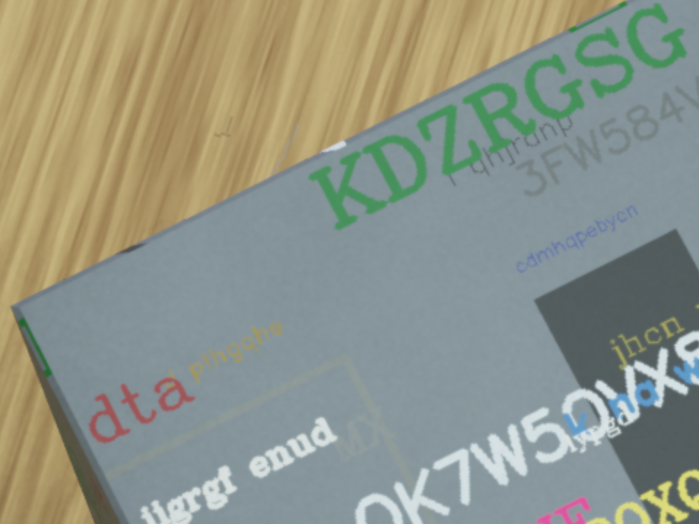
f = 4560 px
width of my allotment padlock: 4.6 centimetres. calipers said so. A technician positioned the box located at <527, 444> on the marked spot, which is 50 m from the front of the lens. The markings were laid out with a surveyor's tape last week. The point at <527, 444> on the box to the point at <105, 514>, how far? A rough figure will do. 7 centimetres
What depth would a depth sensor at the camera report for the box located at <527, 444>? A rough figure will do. That 50 m doesn't fit this picture. I'd estimate 50 centimetres.
